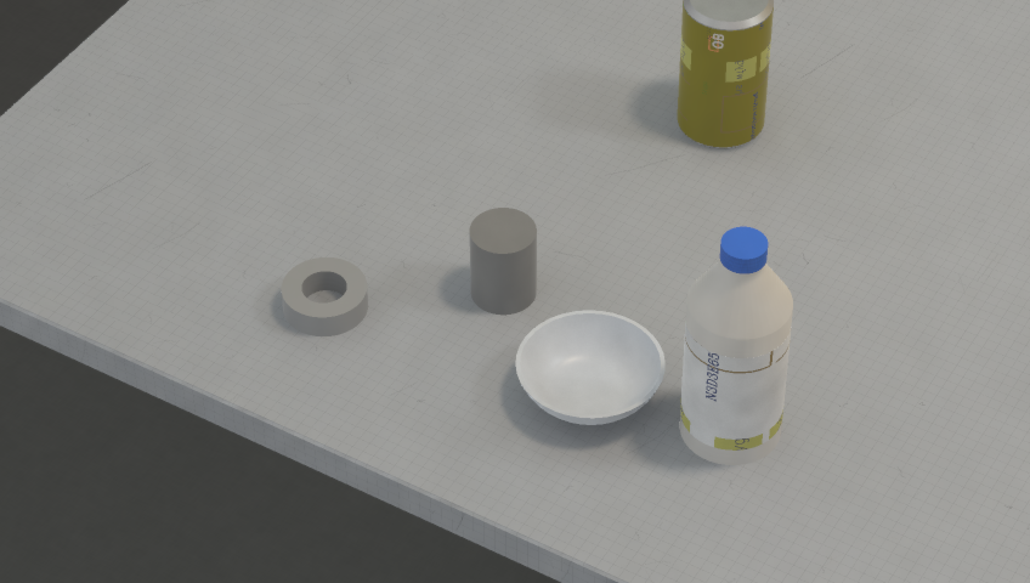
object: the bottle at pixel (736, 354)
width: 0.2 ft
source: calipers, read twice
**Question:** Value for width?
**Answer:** Based on your figure, 0.2 ft.

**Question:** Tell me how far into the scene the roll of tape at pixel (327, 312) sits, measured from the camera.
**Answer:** Depth: 5.7 ft.

